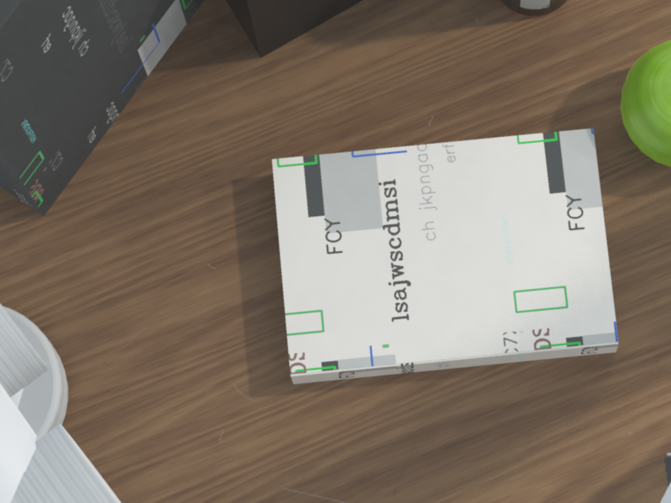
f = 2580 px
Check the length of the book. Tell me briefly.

About 0.2 metres, I think.

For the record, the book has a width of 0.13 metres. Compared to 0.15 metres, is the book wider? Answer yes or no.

no

